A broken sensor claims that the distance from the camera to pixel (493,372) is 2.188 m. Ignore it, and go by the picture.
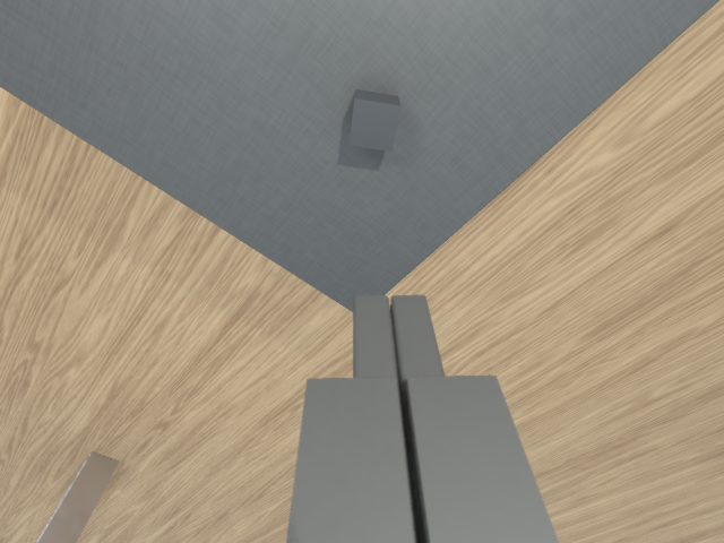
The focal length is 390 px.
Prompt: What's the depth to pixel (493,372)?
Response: ~1.686 m

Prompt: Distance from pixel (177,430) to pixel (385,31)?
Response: ~2.13 m

